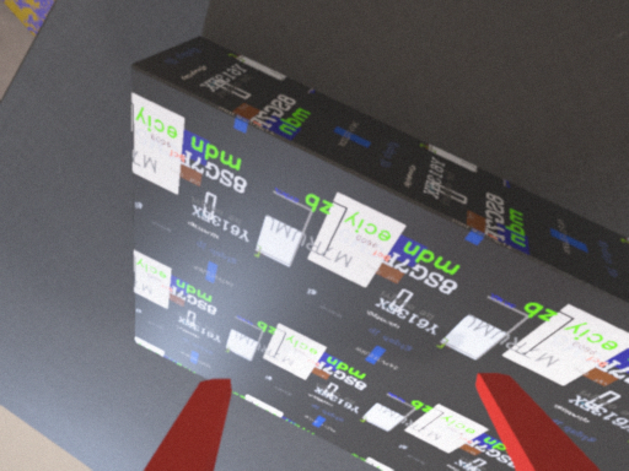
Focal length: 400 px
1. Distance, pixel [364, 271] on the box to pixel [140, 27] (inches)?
4.6
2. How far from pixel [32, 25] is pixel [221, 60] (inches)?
59.3
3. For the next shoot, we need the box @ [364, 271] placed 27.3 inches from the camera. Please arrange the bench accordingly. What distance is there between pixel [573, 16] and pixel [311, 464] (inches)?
13.4
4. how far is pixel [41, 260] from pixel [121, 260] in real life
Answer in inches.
3.1
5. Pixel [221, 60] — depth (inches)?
5.1
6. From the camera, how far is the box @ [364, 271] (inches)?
5.1
